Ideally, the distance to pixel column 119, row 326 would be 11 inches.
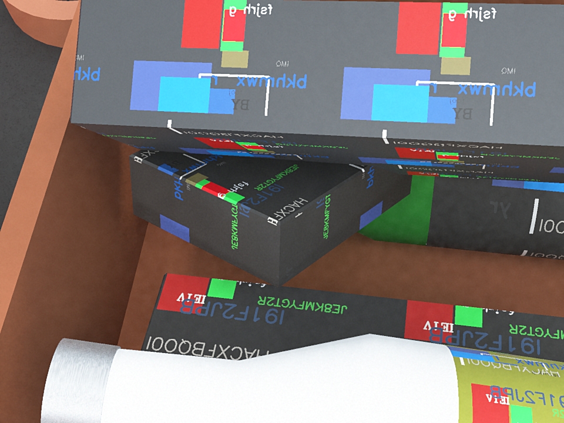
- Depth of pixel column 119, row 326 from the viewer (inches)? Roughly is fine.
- 16 inches
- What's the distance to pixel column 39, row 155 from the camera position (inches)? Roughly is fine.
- 12 inches
